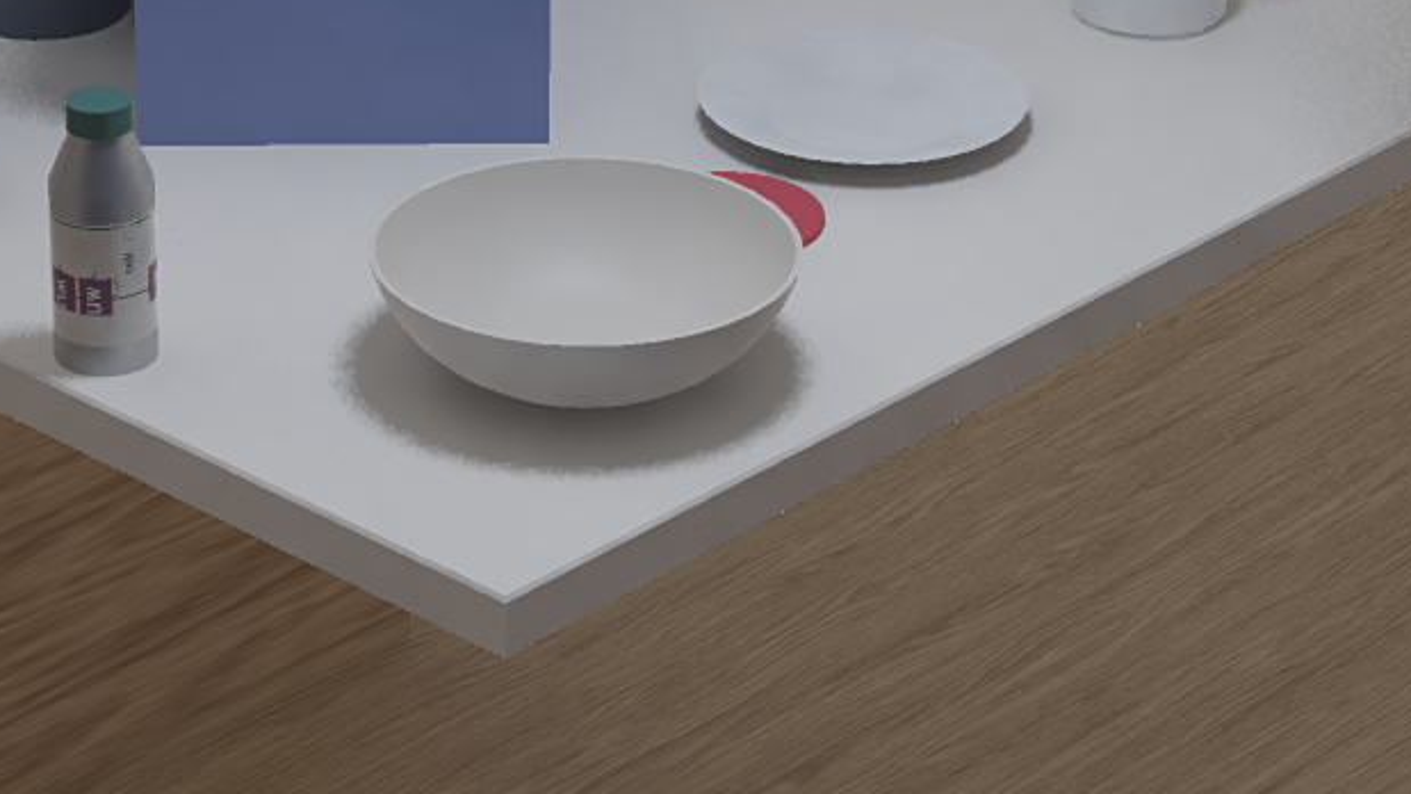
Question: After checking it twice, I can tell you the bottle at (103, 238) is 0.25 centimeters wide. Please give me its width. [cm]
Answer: 0.25 centimeters can't be right. It looks like about 4 centimeters.

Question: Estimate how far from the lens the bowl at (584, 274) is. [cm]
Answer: 242 centimeters

